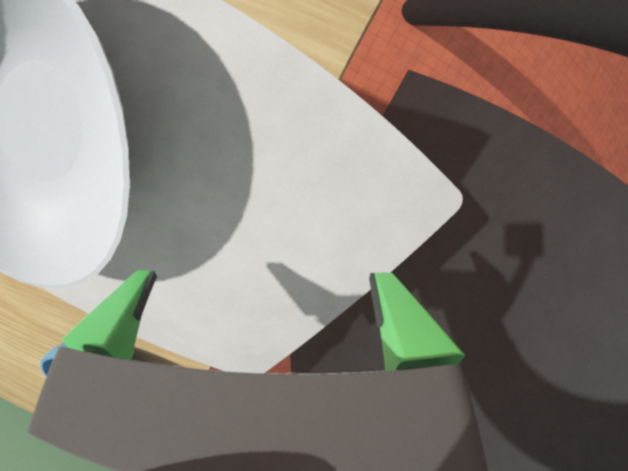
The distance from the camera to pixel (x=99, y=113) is 12.7 cm.
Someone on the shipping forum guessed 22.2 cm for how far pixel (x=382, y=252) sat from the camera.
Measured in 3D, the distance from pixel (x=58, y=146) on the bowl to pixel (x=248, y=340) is 21.6 cm.
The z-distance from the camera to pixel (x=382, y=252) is 21.2 cm.
